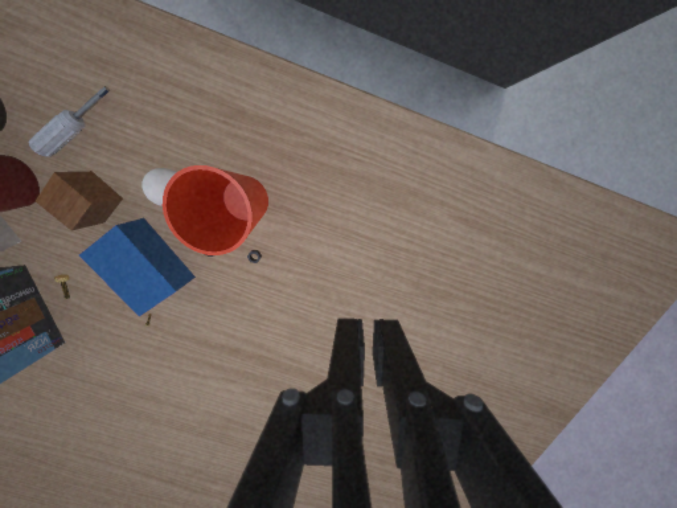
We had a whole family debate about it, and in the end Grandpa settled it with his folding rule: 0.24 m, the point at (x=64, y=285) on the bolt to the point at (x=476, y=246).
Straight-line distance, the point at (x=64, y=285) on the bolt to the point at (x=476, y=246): 0.24 m.
